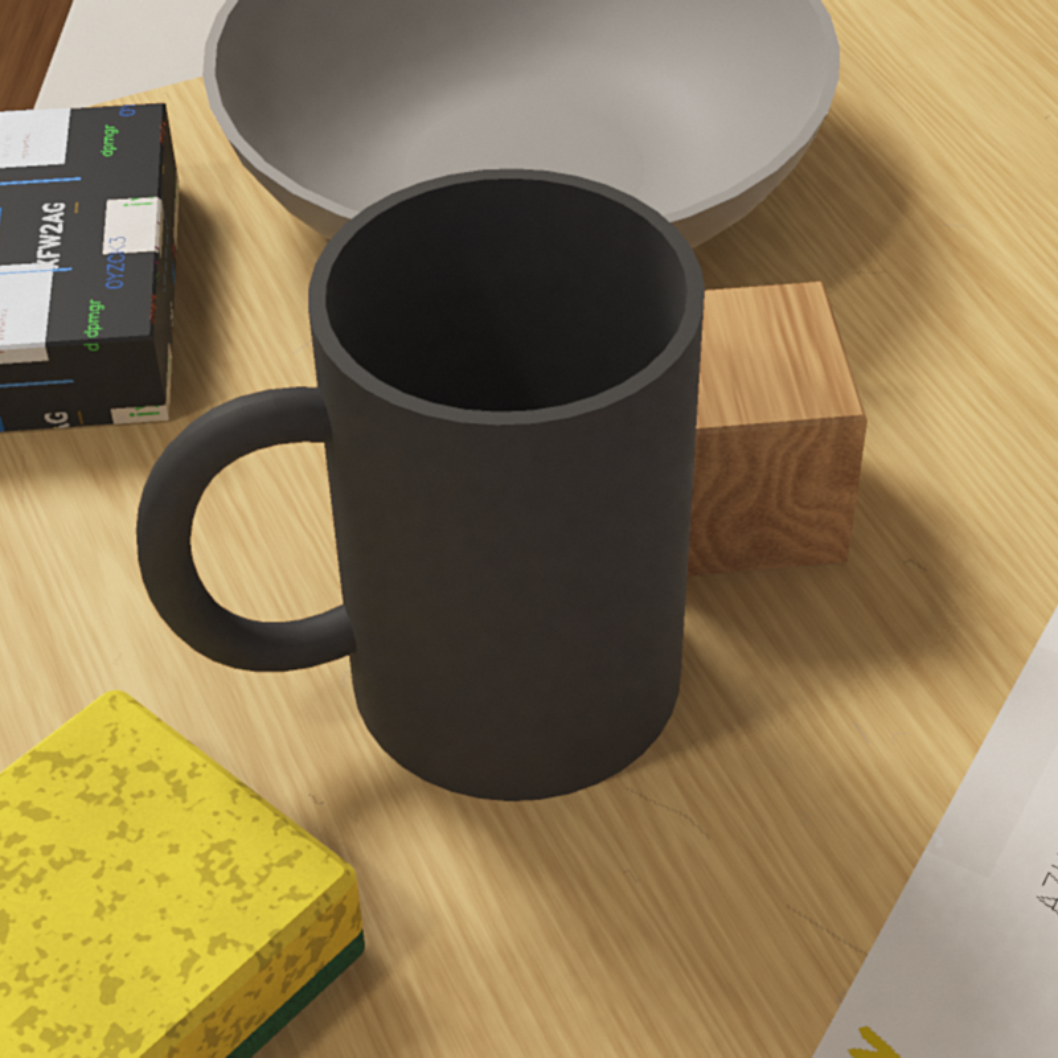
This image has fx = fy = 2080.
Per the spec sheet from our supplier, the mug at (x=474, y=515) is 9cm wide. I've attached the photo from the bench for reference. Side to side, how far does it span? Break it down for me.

Physical span = 9.0 cm, as given
No estimate is needed, so the answer is 9.0 cm.
